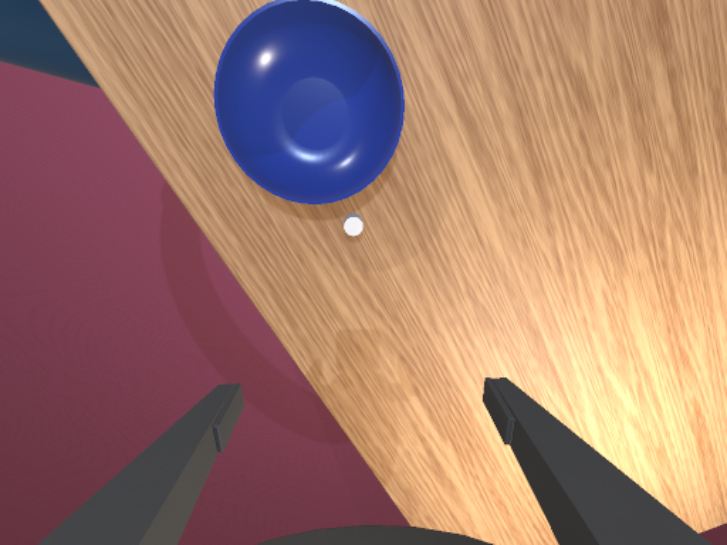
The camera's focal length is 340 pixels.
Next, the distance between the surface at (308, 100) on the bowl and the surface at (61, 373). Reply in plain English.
Around 53 in.
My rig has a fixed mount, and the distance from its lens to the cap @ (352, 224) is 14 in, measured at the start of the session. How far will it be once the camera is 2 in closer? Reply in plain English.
That would be 12 in.
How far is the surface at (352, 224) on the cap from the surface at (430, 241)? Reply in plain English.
It comes to 3.8 in.
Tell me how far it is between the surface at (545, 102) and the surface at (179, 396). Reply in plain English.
It comes to 54.3 in.
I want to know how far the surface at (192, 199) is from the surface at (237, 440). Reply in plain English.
48.4 in
